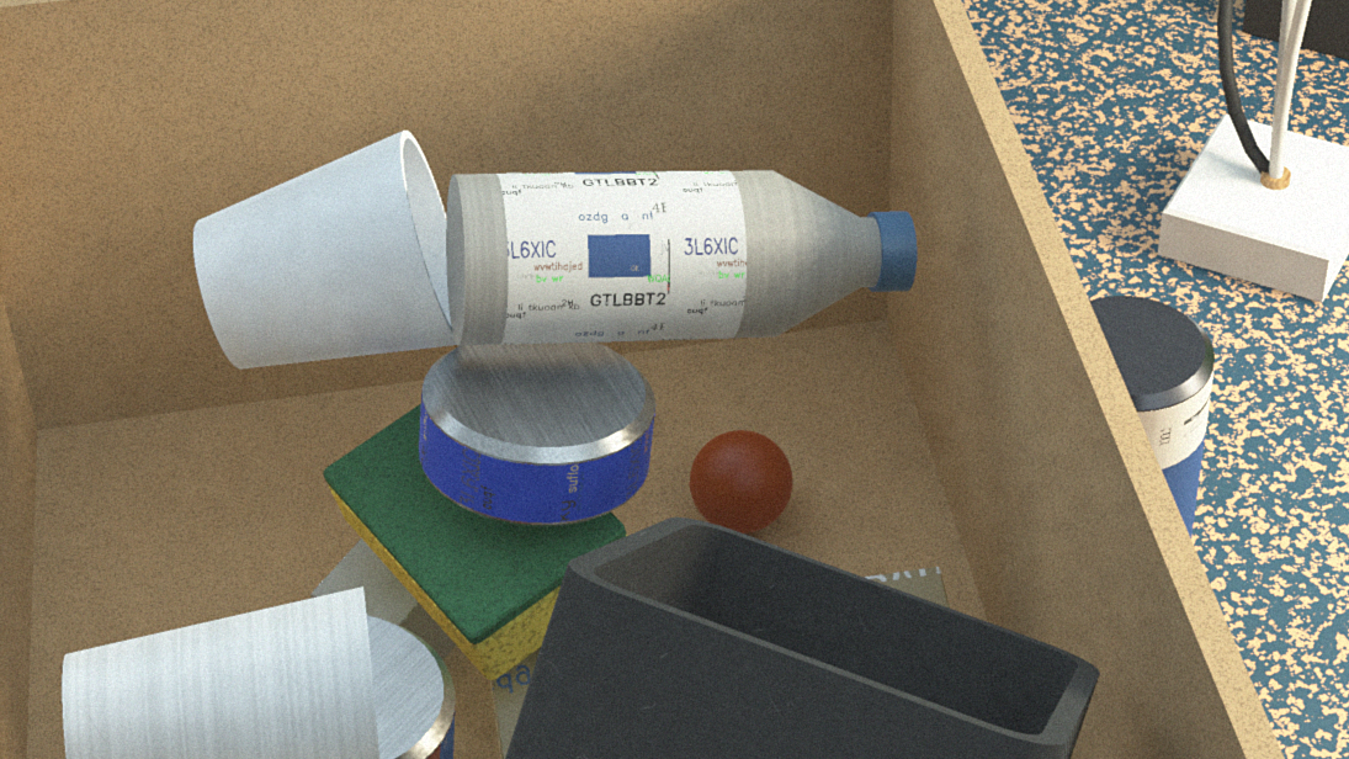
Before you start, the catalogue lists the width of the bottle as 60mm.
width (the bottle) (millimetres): 60
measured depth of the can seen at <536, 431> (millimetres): 936
